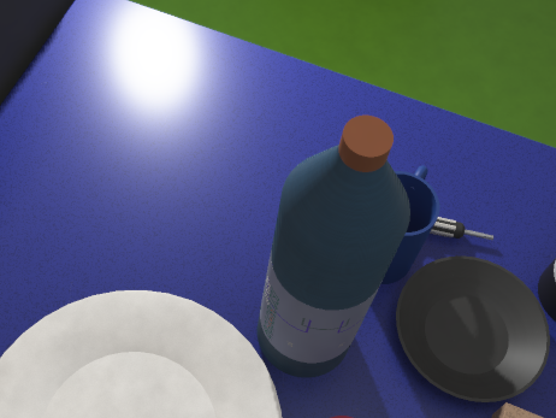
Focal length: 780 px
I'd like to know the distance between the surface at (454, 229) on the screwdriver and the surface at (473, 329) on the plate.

Roughly 102 mm.

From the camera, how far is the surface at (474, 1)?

Roughly 2207 mm.

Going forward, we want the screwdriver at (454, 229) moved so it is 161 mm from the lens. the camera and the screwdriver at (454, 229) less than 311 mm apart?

No.

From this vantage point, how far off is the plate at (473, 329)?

Roughly 736 mm.

